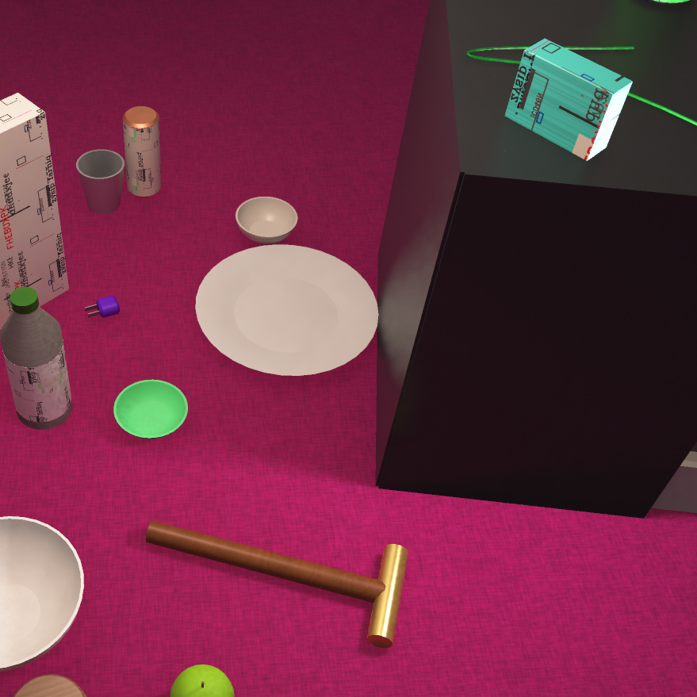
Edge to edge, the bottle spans 7cm.
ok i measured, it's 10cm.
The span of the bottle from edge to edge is 10cm.
